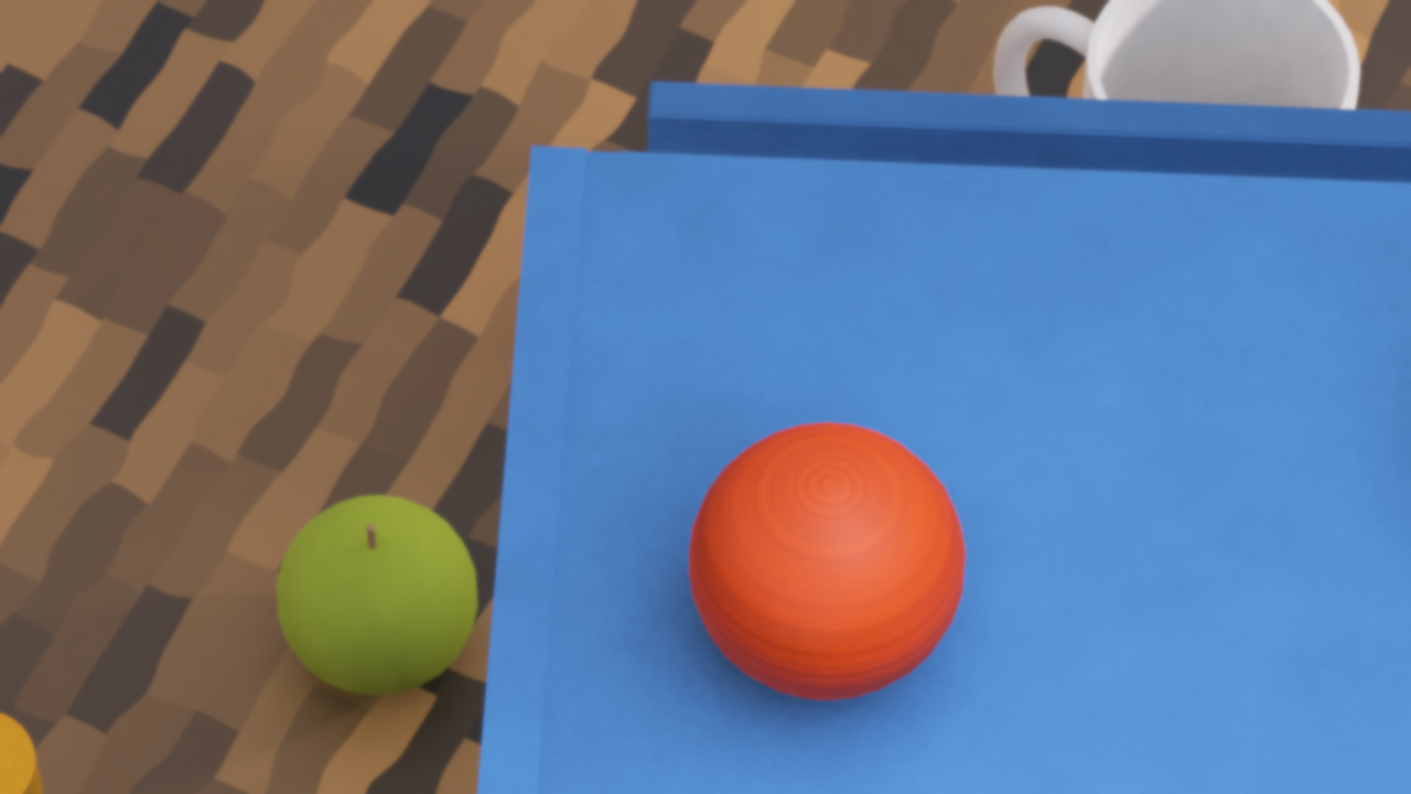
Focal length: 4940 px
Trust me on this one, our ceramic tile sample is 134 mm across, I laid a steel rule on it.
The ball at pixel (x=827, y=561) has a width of 56 mm.
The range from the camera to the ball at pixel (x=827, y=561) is 984 mm.
